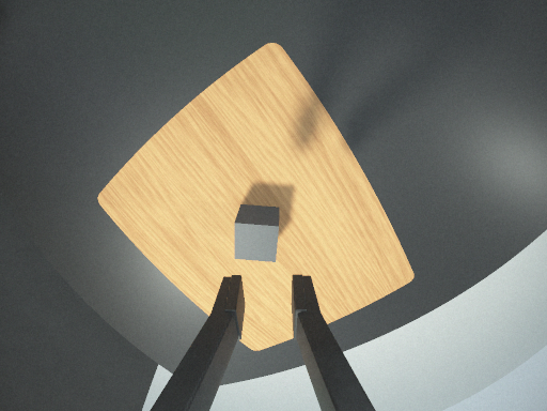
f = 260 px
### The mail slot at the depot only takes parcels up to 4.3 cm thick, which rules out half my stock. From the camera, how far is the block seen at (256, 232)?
about 20.9 cm

